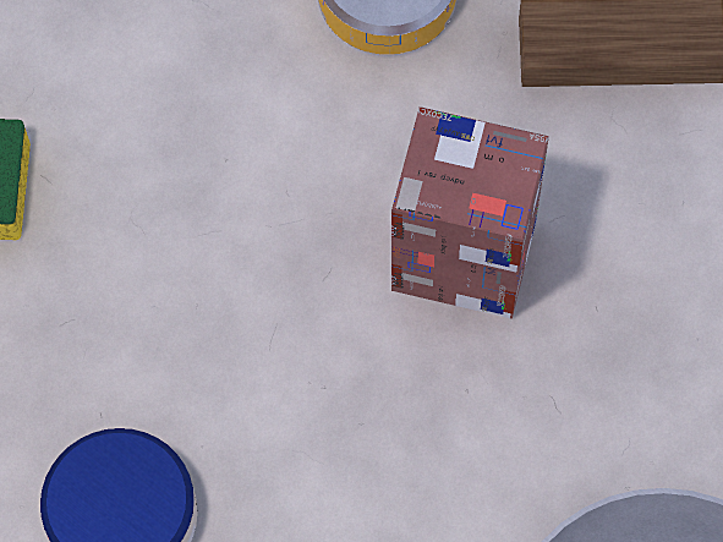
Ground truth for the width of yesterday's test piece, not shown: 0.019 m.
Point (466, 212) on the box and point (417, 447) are 0.16 m apart.
